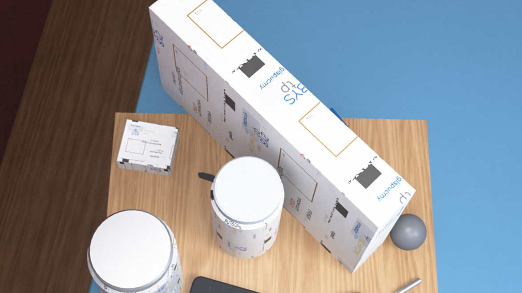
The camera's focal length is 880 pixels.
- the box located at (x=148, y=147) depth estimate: 1027 millimetres.
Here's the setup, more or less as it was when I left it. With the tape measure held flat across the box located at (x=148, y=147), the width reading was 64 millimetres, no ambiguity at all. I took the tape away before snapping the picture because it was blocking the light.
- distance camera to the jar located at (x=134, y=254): 865 millimetres.
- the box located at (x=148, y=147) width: 64 millimetres.
